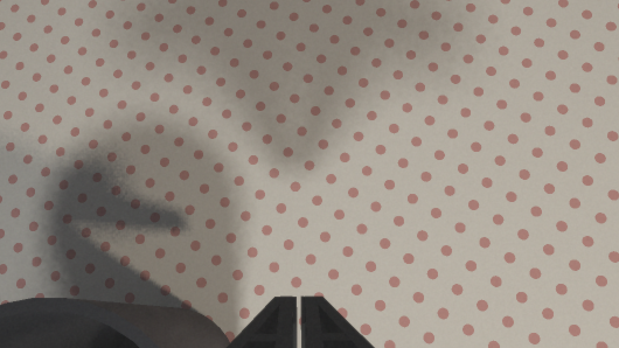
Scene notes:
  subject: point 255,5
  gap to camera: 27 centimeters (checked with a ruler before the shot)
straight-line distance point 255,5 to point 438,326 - 21.3 centimeters.
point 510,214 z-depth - 24 centimeters.
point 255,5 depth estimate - 27 centimeters.
